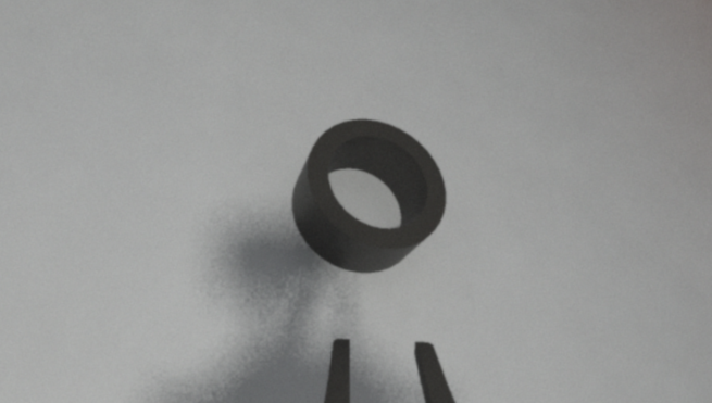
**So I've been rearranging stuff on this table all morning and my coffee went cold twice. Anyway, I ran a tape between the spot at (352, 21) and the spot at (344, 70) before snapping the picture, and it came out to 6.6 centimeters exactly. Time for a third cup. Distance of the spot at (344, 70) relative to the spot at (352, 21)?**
6.6 centimeters

